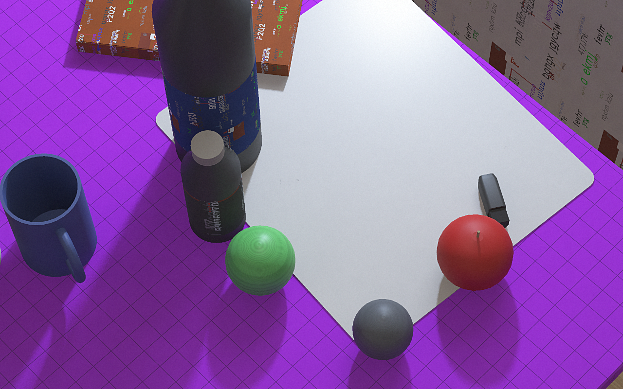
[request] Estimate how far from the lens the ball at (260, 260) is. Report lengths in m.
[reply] 1.45 meters
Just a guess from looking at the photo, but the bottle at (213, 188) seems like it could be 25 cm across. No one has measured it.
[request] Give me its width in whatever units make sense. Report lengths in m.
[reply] 0.05 meters
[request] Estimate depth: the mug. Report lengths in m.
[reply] 1.53 meters
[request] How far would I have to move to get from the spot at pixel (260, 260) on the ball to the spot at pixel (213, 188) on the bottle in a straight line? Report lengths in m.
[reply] 0.08 meters
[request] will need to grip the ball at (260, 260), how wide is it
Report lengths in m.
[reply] 0.07 meters
